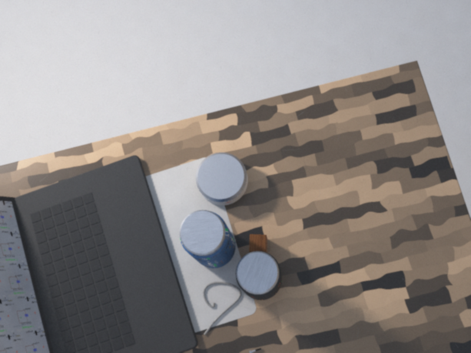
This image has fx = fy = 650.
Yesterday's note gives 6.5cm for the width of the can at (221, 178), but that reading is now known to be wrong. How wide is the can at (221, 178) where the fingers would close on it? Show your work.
Distance from the camera ≈ 106.4 cm
Opposite edges: (203, 160), (240, 197)
Apparent size = sqrt((240 - 203)^2 + (197 - 160)^2) = 52 px
Real size = distance from the camera * apparent size / focal length = 106.4 * 52 / 650 = 8.5 cm
